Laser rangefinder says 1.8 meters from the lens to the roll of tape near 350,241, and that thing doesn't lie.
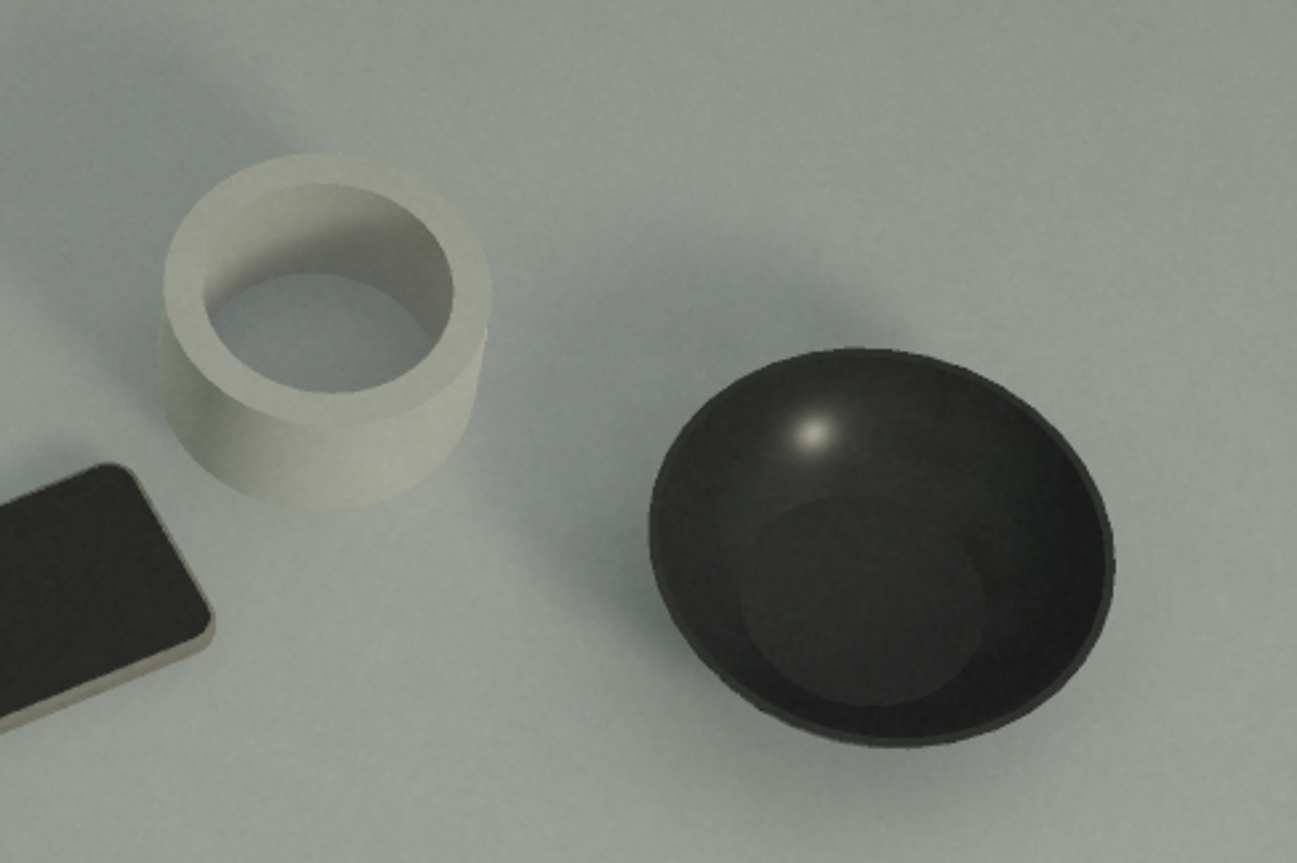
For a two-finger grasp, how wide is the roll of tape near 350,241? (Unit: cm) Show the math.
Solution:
Depth ≈ 180.0 cm (your figure)
Edge pixels: (163, 314), (483, 349)
Size in pixels = sqrt((483 - 163)^2 + (349 - 314)^2) = 322 px
Focal length ≈ 4840 px
Real size = depth * size in pixels / focal length = 180.0 * 322 / 4840 = 12.0 cm
